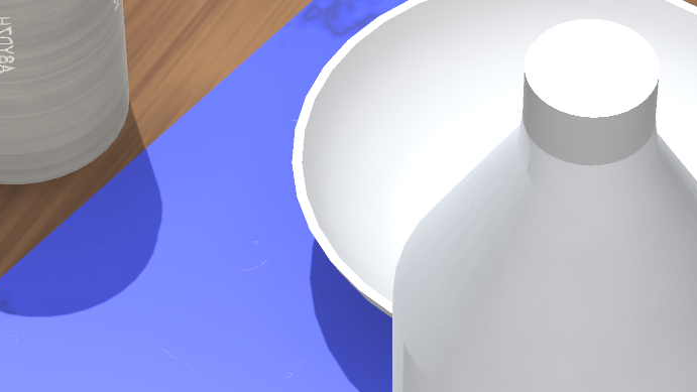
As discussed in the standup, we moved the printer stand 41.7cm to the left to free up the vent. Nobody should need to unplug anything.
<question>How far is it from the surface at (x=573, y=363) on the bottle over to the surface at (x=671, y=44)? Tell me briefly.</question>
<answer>Roughly 38.5cm in a straight line.</answer>
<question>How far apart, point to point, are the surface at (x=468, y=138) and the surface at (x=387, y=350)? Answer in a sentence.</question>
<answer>I'd say 8.8cm.</answer>
